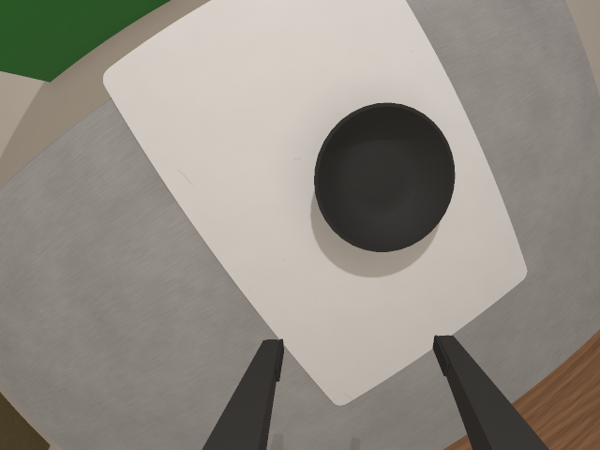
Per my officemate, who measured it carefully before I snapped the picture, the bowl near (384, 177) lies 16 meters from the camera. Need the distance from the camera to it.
Roughly 0.314 meters. The 16 meters figure must have the wrong number or unit.
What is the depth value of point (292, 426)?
0.37 meters
